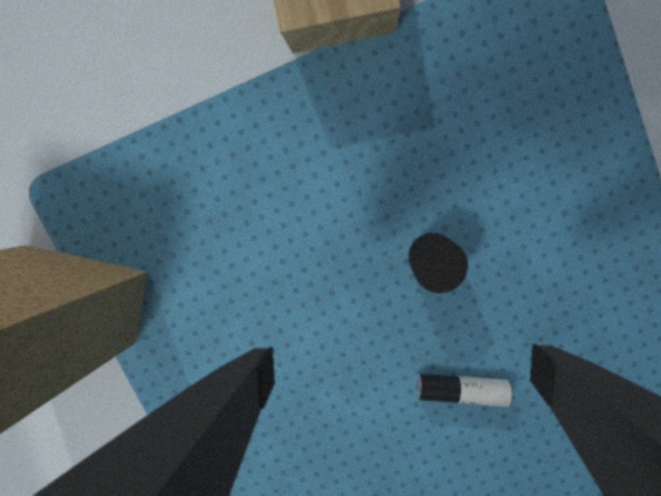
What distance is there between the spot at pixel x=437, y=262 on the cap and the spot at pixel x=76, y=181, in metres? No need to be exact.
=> Close to 0.19 m.
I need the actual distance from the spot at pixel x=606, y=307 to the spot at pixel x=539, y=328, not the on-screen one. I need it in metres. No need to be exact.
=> Roughly 0.04 m in a straight line.
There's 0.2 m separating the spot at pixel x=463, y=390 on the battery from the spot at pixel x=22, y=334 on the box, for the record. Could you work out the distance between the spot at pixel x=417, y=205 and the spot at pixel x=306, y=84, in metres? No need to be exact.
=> I get 0.09 m.
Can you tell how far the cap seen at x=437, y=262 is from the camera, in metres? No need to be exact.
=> That's 0.2 m.
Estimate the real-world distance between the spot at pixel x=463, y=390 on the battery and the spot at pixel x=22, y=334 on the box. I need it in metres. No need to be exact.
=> Based on your figure, 0.2 m.
